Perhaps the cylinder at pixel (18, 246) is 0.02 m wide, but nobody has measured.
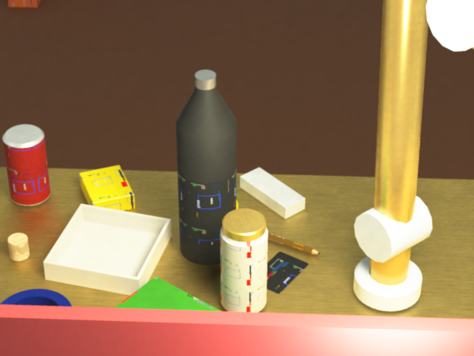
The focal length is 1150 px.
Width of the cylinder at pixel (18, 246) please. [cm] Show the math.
Depth ≈ 177.0 cm
Opposite edges: (9, 248), (28, 245)
Size in the image = √((28 − 9)² + (248 − 245)²) = 19 px
Real size = depth × size in the image ÷ focal length = 177.0 × 19 ÷ 1150 = 2.9 cm
